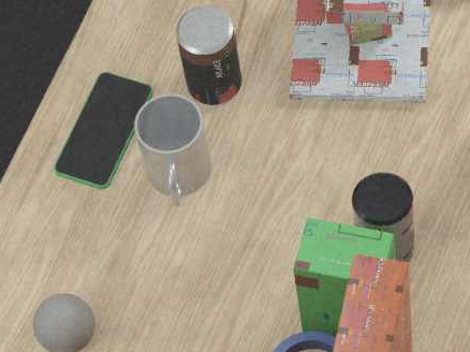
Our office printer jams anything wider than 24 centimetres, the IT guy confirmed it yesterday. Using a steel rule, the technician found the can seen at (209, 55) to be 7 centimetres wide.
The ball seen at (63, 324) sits 254 centimetres from the camera.
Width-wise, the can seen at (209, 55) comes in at 7 centimetres.
